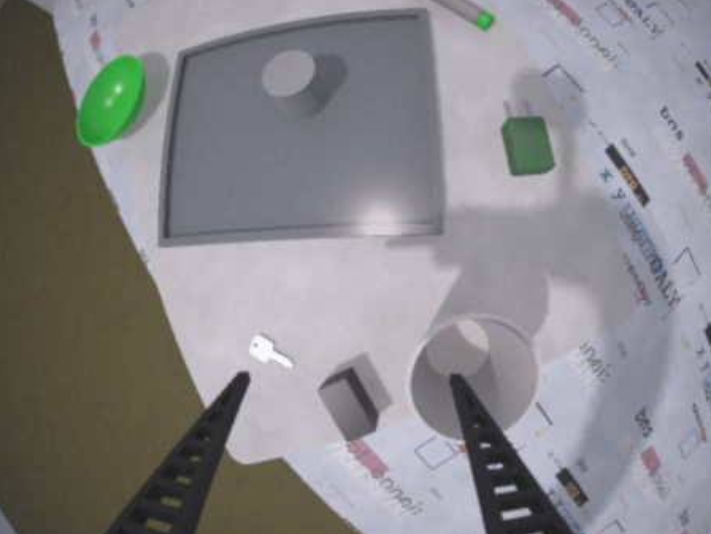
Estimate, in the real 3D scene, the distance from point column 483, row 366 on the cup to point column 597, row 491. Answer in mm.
That's roughly 201 mm.
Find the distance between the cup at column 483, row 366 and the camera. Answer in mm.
249 mm from the camera.
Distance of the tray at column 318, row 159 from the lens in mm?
272 mm from the camera.
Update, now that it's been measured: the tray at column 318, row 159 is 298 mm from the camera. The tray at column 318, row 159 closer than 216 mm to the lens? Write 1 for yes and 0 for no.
0
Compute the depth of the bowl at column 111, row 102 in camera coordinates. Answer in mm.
That's 341 mm.
